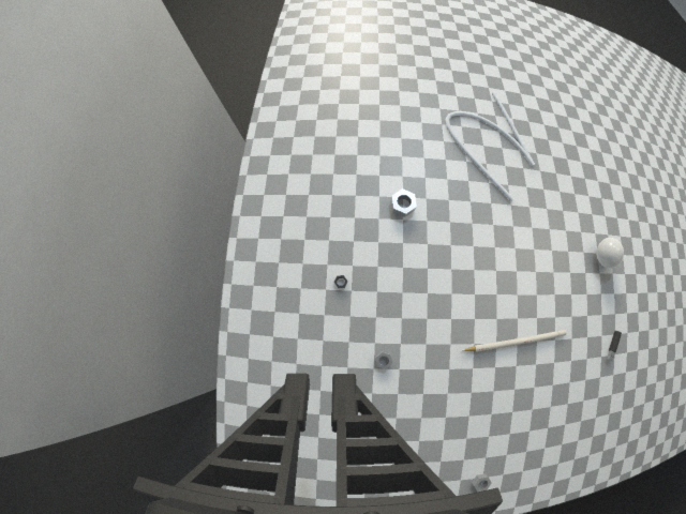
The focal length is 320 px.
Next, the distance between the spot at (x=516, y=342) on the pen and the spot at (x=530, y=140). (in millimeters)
around 272 millimetres

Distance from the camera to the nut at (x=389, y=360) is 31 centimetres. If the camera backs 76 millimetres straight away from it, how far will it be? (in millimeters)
386 millimetres

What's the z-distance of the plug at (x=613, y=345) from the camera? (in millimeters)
around 290 millimetres

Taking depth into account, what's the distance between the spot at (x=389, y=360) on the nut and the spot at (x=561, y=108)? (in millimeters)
around 456 millimetres

